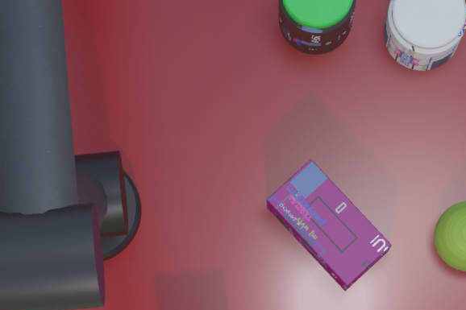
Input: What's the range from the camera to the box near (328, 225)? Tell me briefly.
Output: Roughly 7.1 ft.
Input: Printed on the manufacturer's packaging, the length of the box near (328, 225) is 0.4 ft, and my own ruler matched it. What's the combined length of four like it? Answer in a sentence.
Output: Going by the figure you gave, it's 1.6 ft.
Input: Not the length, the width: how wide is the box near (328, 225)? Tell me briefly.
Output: 0.2 ft
